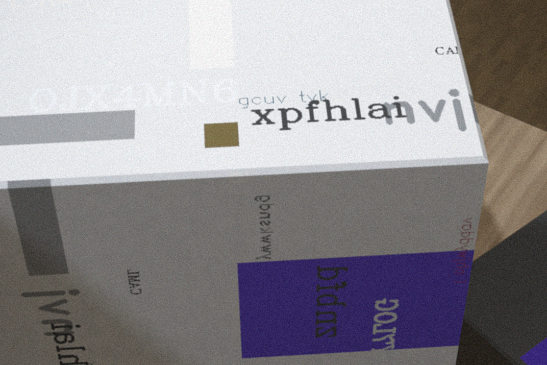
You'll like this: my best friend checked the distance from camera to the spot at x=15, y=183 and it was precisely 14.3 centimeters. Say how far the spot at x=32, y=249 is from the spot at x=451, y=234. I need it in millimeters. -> approx. 50 mm
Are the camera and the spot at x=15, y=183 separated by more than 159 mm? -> no
